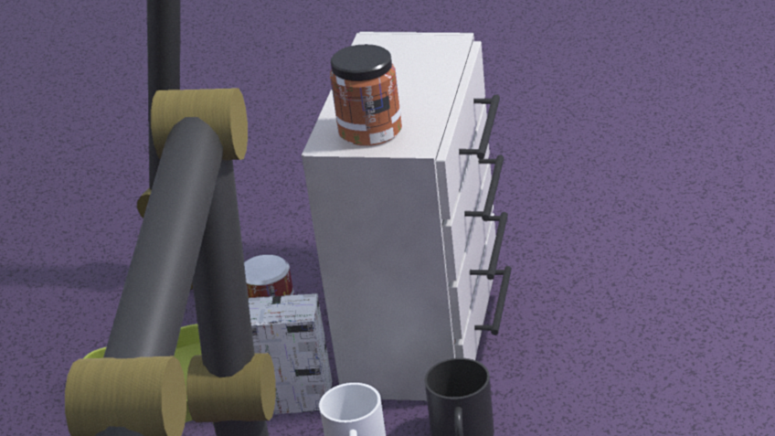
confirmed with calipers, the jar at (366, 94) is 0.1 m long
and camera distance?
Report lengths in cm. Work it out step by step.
Actual size ~ 10.0 cm (your figure)
Opposite edges: (359, 45), (371, 145)
Size in pixels = sqrt((371 - 359)**2 + (145 - 45)**2) = 101 px
Focal length ~ 1460 px
Depth = focal length * actual size / size in pixels = 1460 * 10.0 / 101 = 144.6 cm
